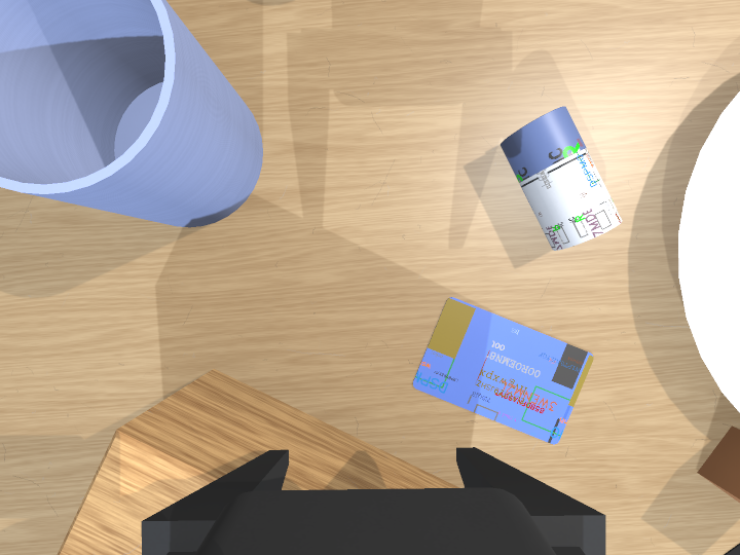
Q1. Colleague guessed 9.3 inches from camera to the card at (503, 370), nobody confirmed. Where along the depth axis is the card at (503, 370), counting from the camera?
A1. 8.3 inches.

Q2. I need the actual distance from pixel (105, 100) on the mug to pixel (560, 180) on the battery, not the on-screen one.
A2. 8.8 inches.

